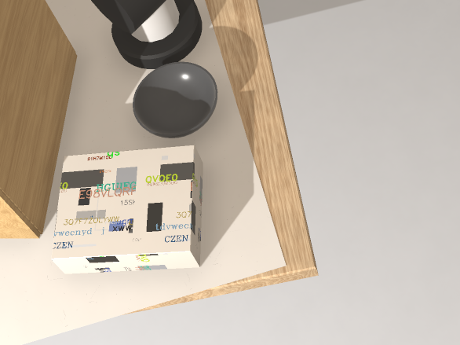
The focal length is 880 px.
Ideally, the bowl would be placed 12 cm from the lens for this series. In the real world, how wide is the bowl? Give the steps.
Depth ≈ 129.1 cm
Endpoints: (133, 100), (217, 100)
Apparent size = 217 - 133 = 84 px
True size = depth · apparent size / focal length = 129.1 · 84 / 880 = 12.3 cm
